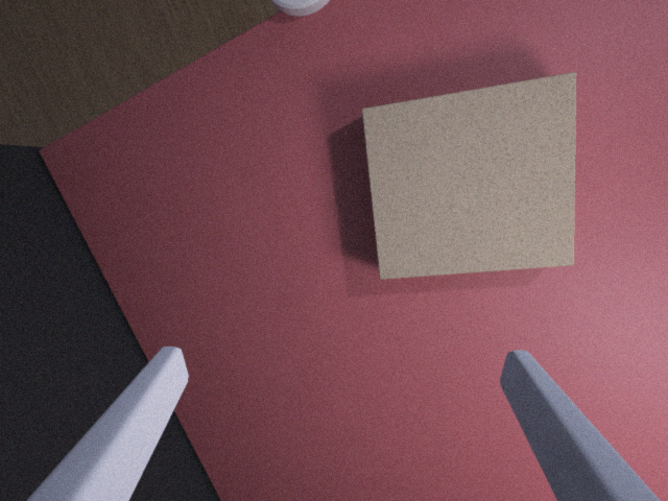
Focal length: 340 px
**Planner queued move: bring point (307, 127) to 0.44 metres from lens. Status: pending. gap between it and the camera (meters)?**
~0.398 metres

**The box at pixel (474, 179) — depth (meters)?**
~0.343 metres

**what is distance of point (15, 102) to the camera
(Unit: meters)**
~1.161 metres

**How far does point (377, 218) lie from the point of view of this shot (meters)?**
~0.369 metres

